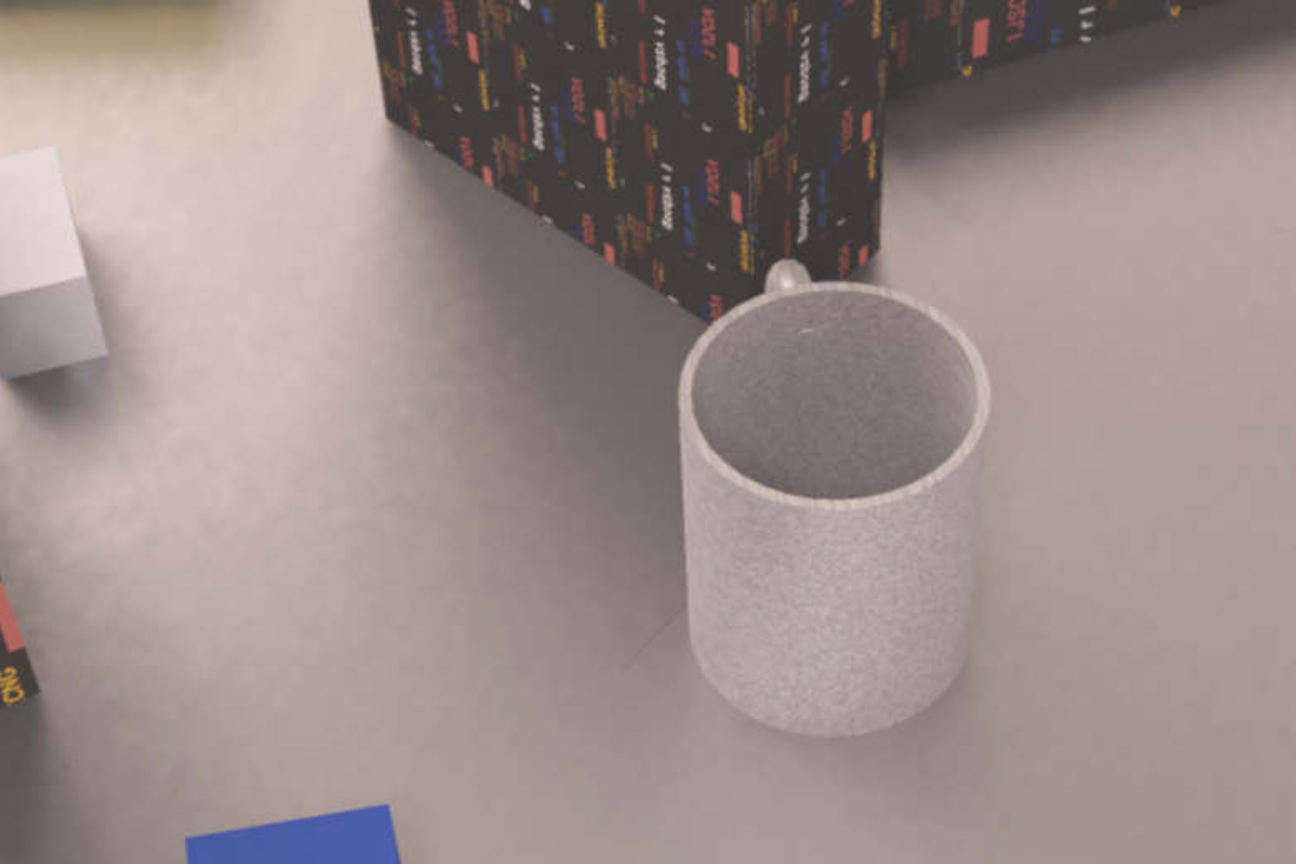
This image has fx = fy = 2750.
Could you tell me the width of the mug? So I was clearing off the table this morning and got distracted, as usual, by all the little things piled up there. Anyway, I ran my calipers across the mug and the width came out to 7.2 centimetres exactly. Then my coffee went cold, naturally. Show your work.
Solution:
Actual size ≈ 7.2 cm, as given
So the width is 7.2 cm.
